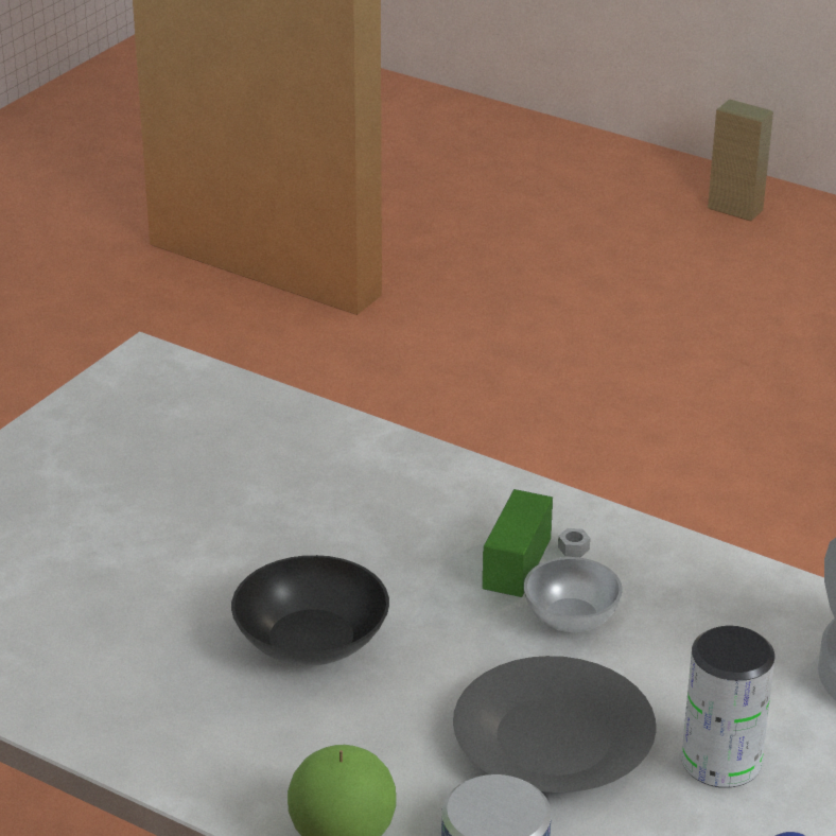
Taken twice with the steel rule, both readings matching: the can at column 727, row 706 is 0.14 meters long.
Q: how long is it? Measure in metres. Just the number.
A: 0.14
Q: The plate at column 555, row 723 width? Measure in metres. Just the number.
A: 0.17
